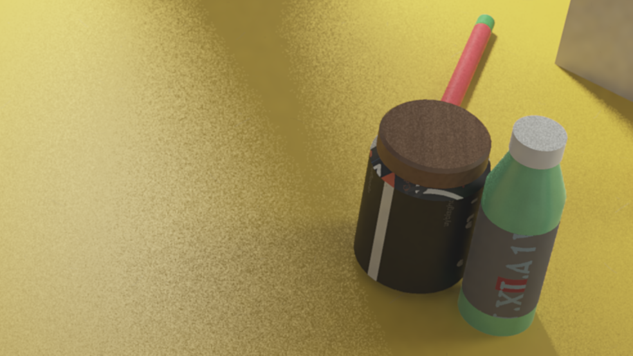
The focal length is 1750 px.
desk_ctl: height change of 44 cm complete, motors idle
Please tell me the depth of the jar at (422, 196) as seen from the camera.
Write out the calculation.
Actual span ≈ 11.4 cm
Edge pixels: (396, 289), (445, 102)
Span in the image = √((445 − 396)² + (289 − 102)²) = 193 px
Depth = focal length × actual span / span in the image = 1750 × 11.4 / 193 = 103.4 cm
